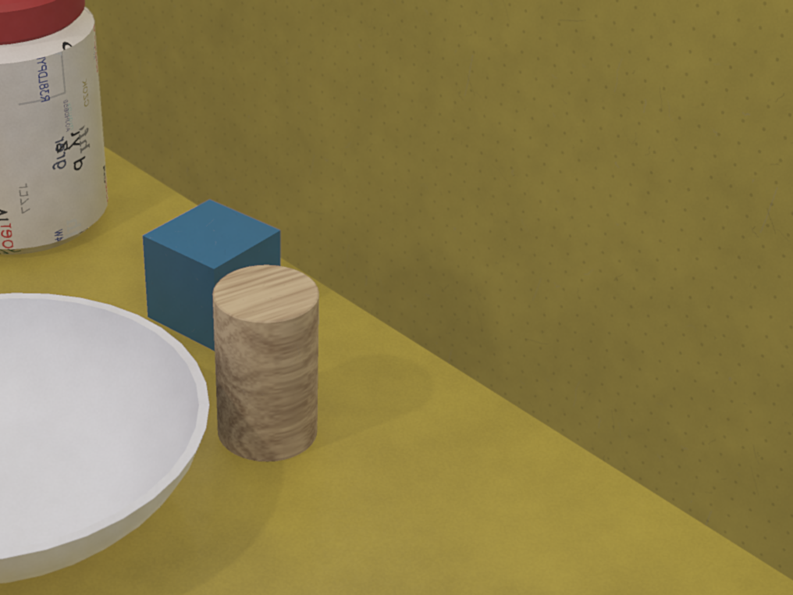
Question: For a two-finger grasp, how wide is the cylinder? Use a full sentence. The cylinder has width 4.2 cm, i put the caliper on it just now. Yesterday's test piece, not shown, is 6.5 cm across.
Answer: Width-wise, the cylinder comes in at 4.2 cm.

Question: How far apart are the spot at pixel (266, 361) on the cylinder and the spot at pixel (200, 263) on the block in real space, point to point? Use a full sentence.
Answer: Measured point to point, the spot at pixel (266, 361) on the cylinder and the spot at pixel (200, 263) on the block are 9.2 cm apart.

